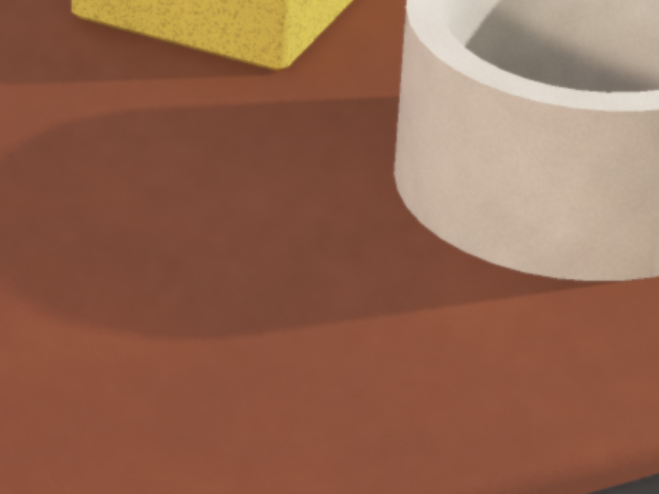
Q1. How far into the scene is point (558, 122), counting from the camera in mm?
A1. 806

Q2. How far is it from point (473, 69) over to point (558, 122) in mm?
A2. 26

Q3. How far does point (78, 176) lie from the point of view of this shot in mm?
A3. 857

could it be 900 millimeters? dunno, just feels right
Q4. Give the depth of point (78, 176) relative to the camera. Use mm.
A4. 857

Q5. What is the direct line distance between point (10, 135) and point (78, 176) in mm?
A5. 26

